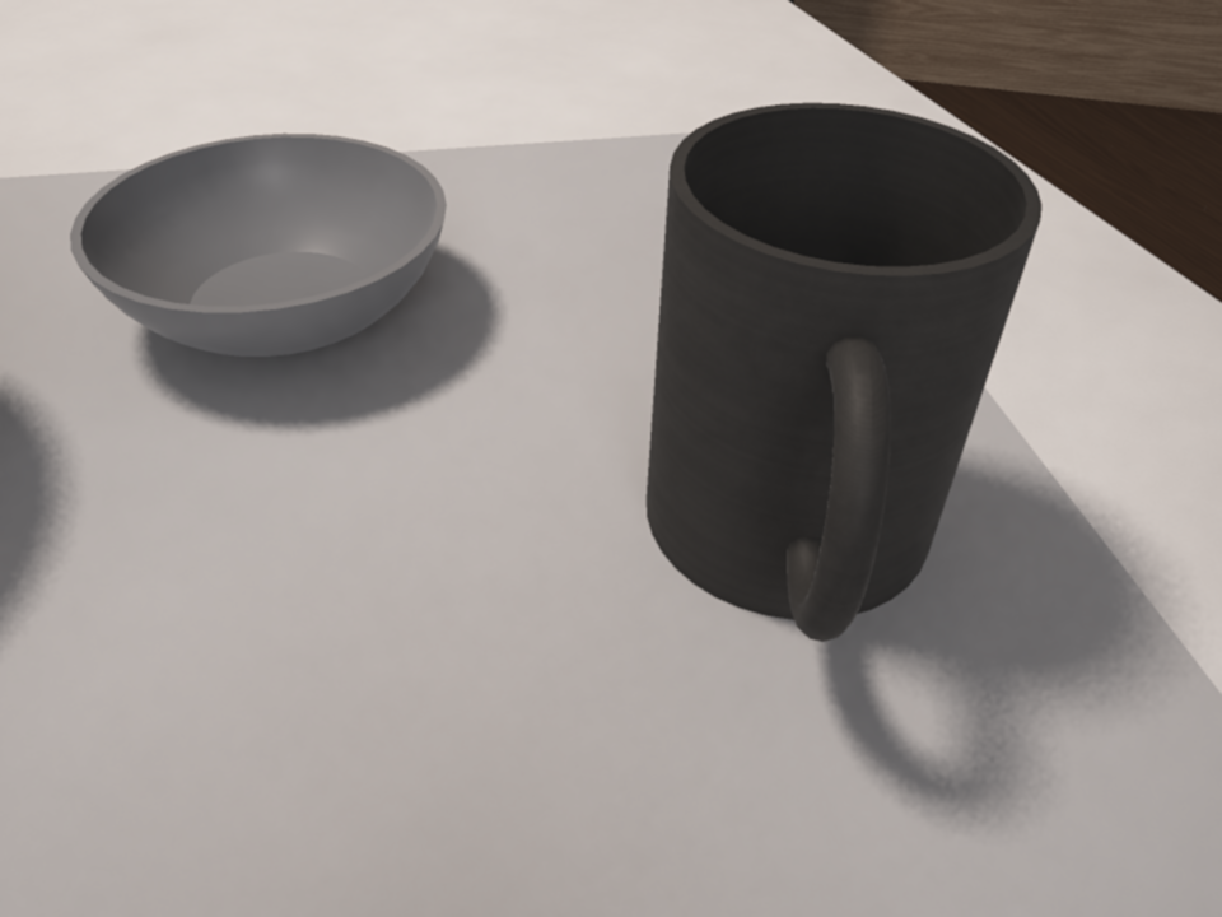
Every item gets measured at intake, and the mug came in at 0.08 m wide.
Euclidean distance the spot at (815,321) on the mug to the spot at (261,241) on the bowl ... 0.264 m.
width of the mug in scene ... 0.08 m.
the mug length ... 0.136 m.
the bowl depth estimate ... 0.407 m.
